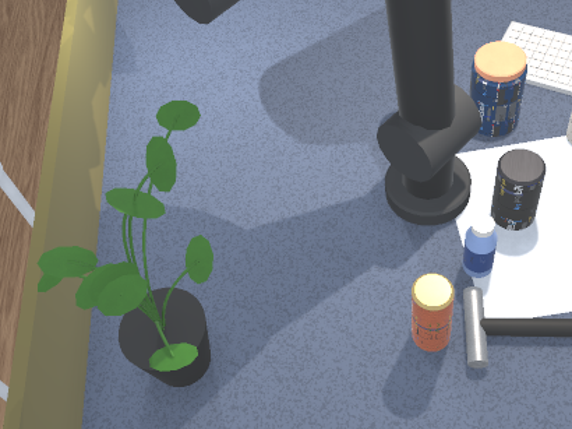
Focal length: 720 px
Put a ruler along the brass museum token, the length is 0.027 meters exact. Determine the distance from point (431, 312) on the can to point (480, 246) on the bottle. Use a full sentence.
The segment joining point (431, 312) on the can and point (480, 246) on the bottle has a length of 0.145 meters.

